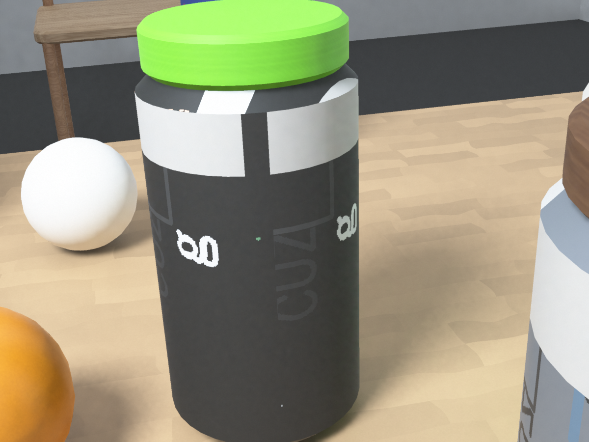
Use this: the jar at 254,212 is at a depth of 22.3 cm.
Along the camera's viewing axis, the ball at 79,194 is 37.3 cm out.
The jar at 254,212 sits 22.3 cm from the camera.
